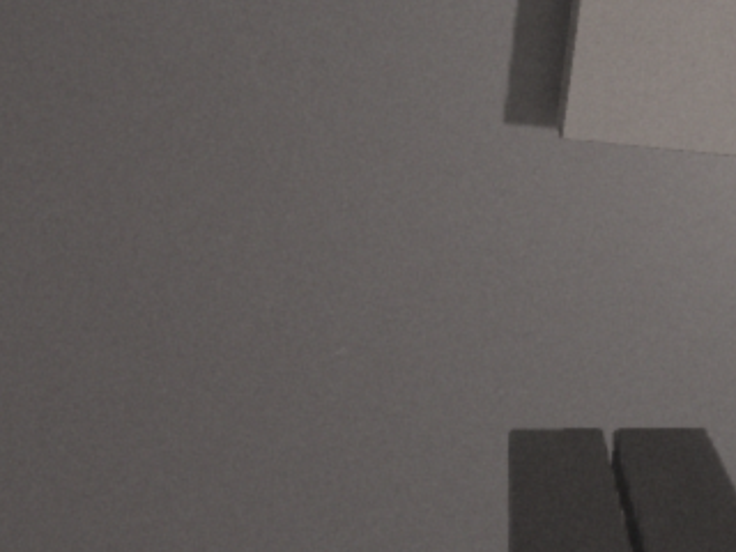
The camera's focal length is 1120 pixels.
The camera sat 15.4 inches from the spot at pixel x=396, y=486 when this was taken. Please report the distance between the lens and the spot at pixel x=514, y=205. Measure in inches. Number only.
13.6
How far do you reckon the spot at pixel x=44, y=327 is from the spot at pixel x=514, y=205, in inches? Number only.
6.3
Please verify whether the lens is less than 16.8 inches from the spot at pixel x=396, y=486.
Yes
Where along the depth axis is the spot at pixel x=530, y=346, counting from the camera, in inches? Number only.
14.3
